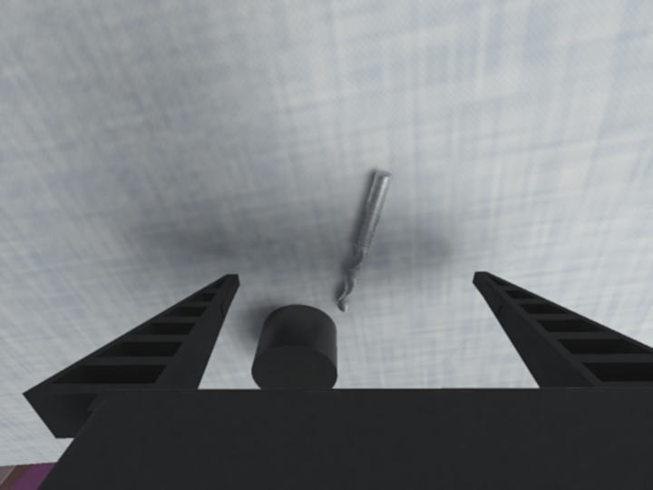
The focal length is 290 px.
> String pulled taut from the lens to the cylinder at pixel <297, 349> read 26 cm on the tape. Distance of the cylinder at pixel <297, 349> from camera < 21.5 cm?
No.
